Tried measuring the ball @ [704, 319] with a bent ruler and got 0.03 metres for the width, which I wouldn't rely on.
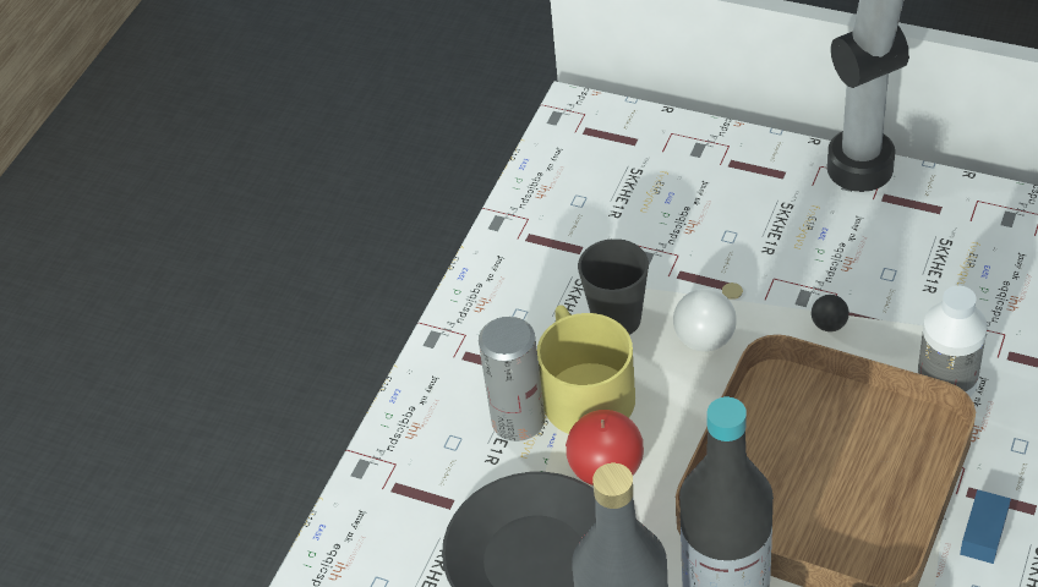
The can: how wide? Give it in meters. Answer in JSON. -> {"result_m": 0.05}
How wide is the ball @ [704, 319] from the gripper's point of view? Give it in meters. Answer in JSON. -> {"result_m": 0.06}
